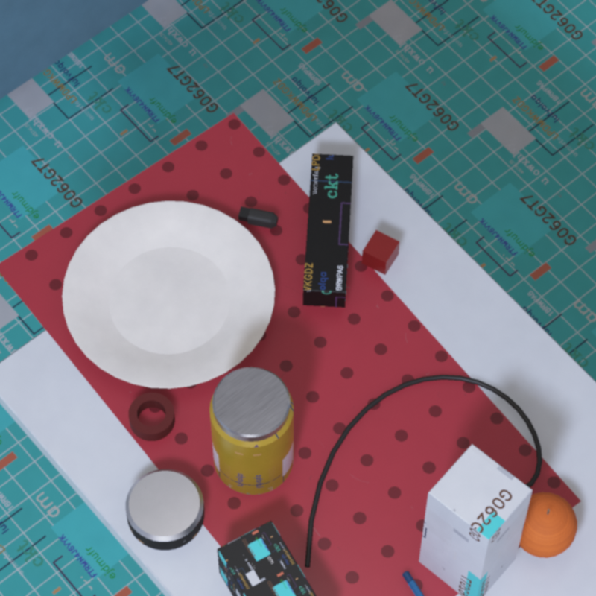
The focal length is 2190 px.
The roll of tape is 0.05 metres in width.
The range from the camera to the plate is 2.5 metres.
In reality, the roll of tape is 0.05 metres wide.
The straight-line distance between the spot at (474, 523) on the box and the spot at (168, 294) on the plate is 0.52 metres.
